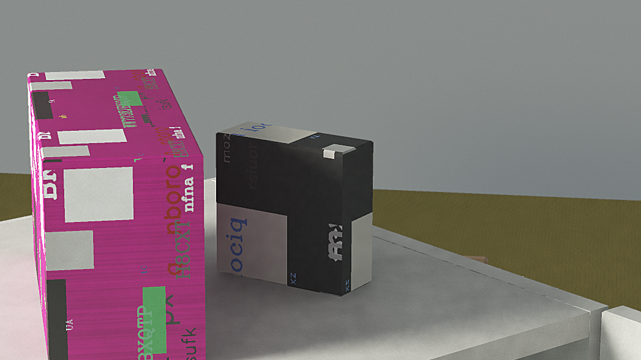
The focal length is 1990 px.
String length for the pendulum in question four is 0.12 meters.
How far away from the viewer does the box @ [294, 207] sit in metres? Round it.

0.95

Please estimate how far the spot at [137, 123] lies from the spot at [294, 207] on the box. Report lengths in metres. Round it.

0.1

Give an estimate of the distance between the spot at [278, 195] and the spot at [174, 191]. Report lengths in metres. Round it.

0.13

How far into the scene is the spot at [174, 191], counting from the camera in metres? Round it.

0.83

